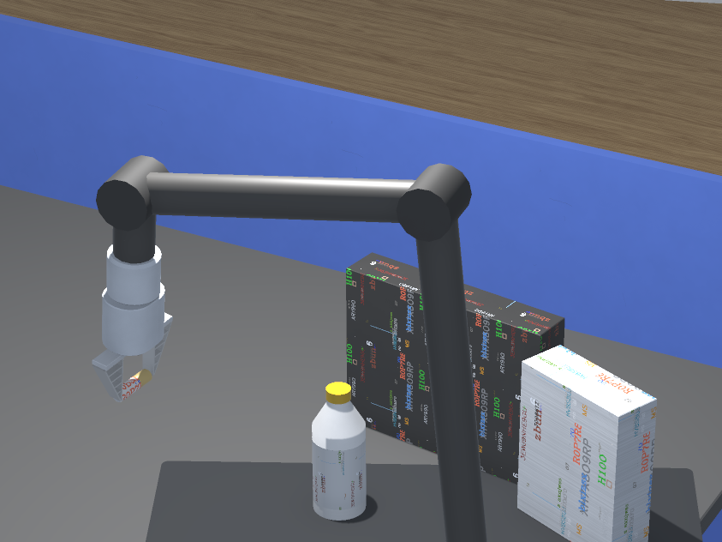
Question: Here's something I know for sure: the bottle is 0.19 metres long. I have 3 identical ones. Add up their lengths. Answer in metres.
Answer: That comes to 0.57 metres.

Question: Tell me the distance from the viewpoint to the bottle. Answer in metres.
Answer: 3.19 metres.

